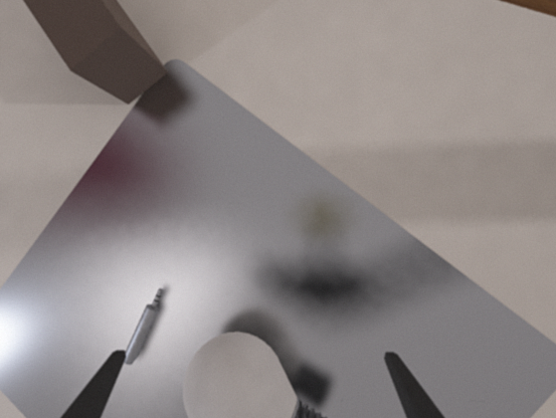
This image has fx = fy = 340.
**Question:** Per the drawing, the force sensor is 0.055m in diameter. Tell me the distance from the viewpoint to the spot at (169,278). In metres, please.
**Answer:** approximately 0.235 metres

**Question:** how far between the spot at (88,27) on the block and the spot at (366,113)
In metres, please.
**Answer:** approximately 0.169 metres

